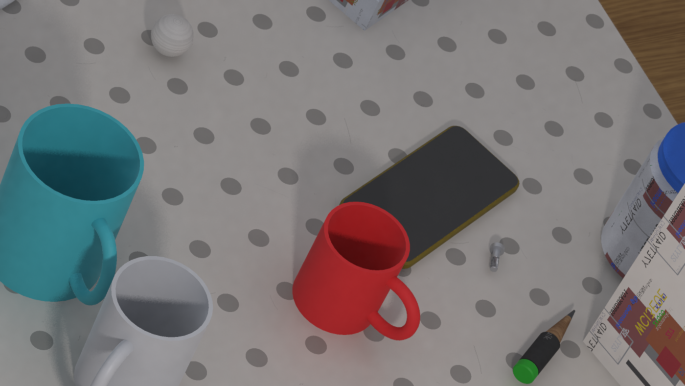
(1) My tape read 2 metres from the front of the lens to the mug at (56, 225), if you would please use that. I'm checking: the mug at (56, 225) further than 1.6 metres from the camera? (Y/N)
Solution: Y
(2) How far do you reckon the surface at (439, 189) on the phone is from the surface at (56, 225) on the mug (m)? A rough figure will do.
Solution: about 0.4 metres
